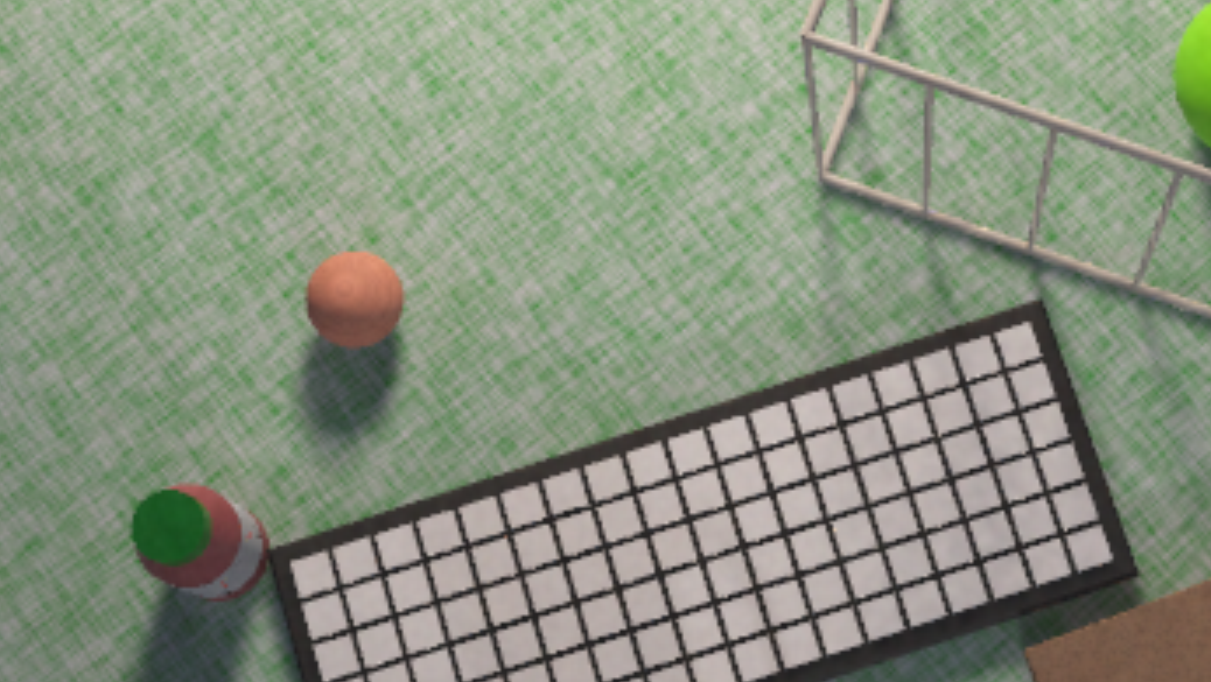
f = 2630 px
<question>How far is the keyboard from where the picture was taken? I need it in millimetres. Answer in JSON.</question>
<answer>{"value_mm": 1141}</answer>
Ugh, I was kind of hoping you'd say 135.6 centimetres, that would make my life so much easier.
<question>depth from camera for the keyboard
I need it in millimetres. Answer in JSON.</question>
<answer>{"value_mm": 1141}</answer>
